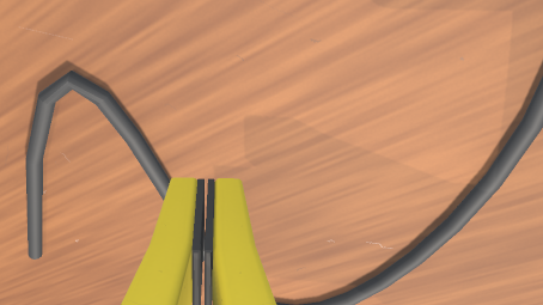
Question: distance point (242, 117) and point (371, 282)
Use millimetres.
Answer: Straight line: 85 mm.

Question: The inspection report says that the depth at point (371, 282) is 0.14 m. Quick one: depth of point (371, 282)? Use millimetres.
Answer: Based on your figure, 140 mm.

